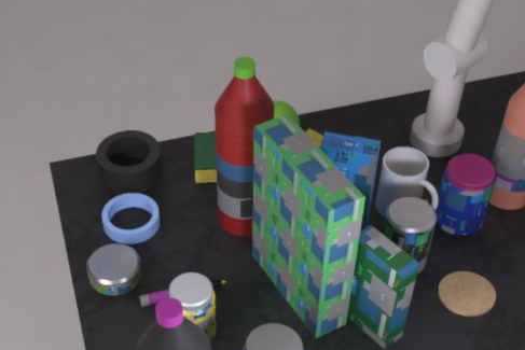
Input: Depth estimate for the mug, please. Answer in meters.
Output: Depth: 1.38 m.
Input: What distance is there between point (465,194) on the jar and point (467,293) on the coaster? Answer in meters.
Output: They're about 0.15 m apart.
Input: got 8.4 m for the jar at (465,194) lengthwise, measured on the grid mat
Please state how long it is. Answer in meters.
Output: That 8.4 m doesn't fit this picture. I'd estimate 0.13 m.
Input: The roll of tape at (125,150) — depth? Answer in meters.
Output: About 1.56 m.
